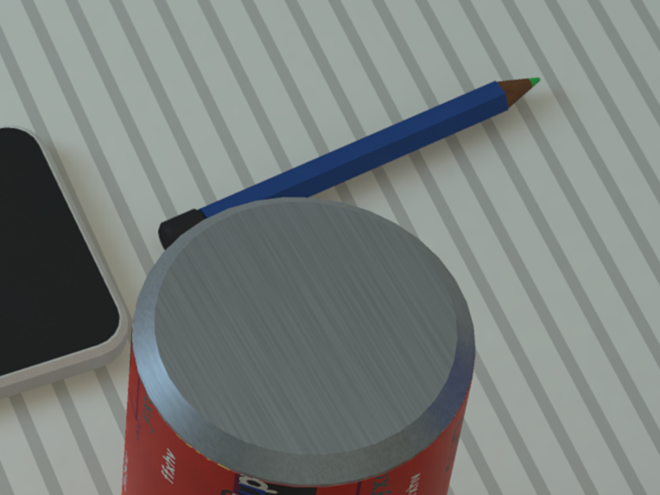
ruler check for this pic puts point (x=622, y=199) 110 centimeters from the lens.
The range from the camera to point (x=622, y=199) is 110 centimeters.
